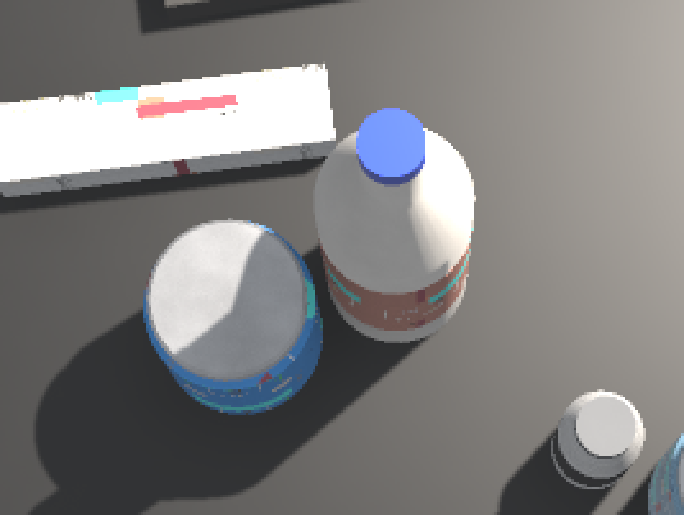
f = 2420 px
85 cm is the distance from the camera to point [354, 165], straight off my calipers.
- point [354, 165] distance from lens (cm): 85
